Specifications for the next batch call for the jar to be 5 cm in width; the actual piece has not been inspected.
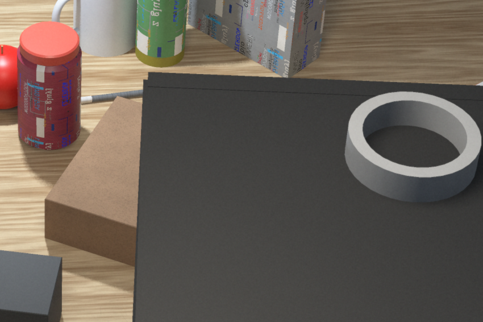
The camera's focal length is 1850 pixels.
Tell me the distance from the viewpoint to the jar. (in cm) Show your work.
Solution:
True size ~ 7.1 cm
Edges: (17, 85), (80, 85)
Apparent size = 80 - 17 = 63 px
Distance = focal length * true size / apparent size = 1850 * 7.1 / 63 = 208.5 cm
